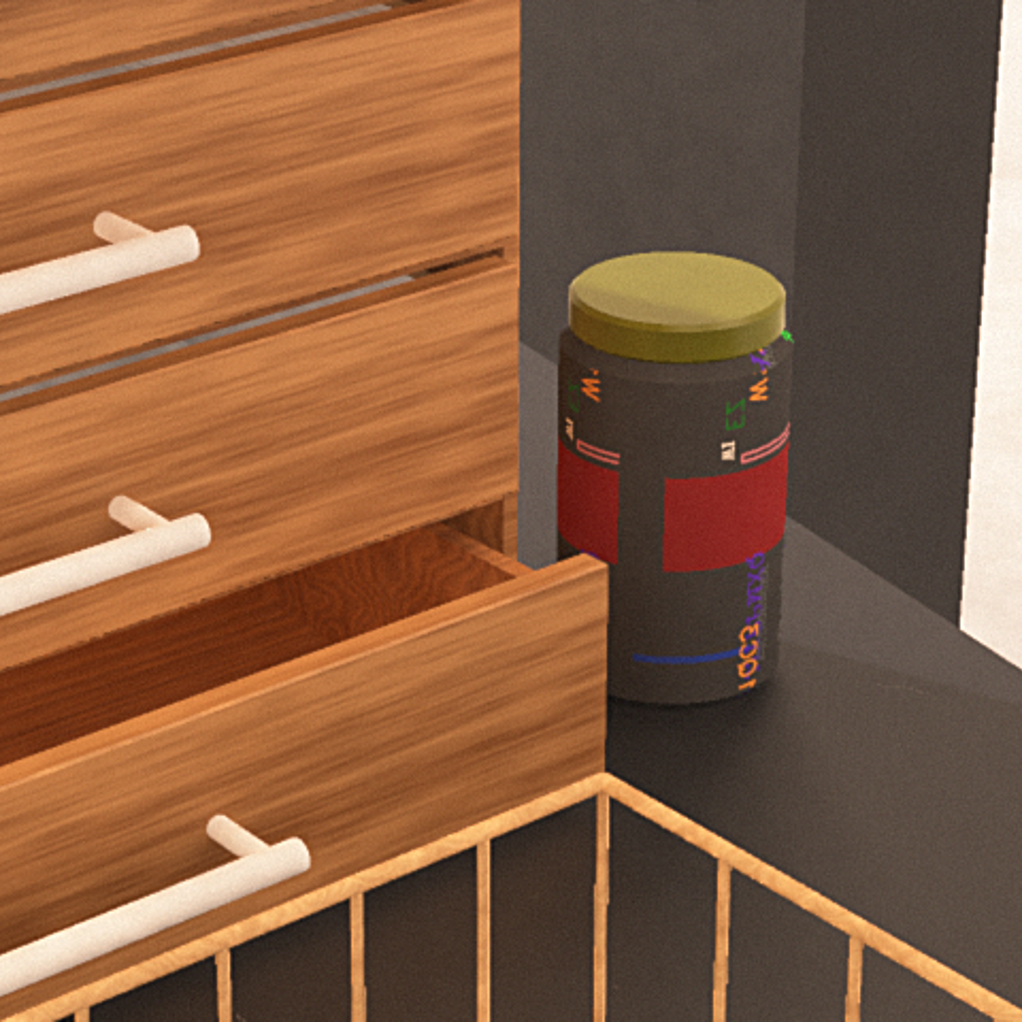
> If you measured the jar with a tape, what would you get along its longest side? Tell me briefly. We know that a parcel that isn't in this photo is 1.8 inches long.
6.6 inches.
